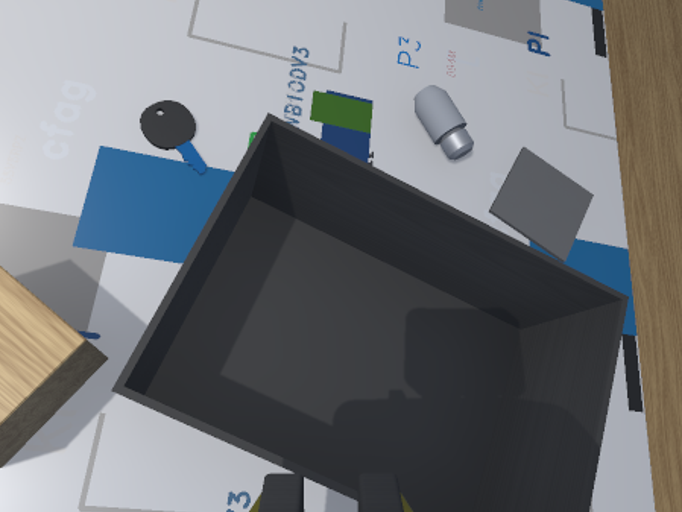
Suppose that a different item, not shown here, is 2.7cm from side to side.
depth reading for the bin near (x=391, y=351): 26.7cm
